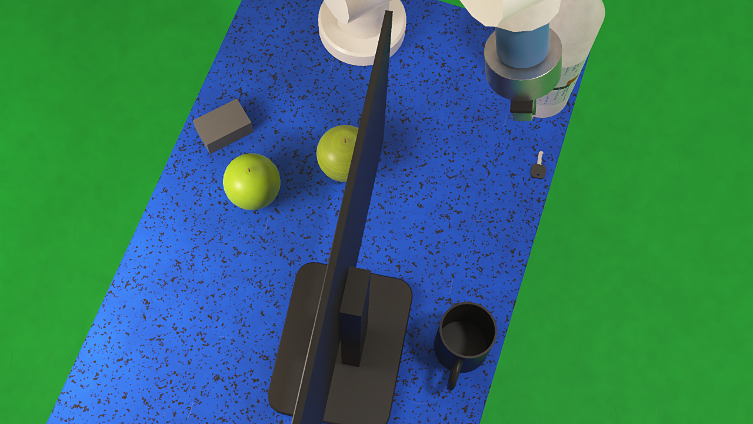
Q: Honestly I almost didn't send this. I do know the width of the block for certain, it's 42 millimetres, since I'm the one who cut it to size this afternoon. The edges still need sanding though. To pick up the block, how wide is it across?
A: 42 millimetres.
